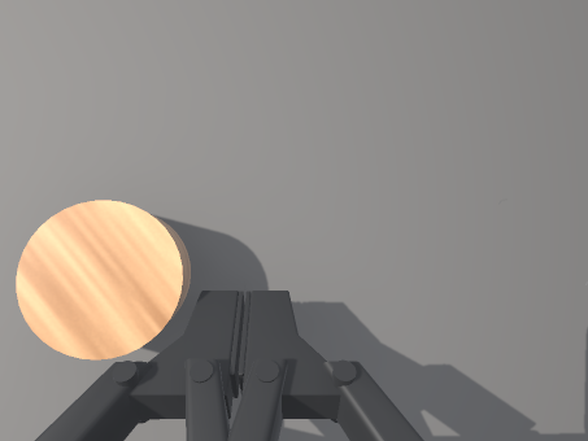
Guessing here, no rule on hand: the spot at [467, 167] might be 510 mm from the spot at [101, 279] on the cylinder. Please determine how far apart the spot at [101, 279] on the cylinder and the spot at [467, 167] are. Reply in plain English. The distance is about 111 mm.
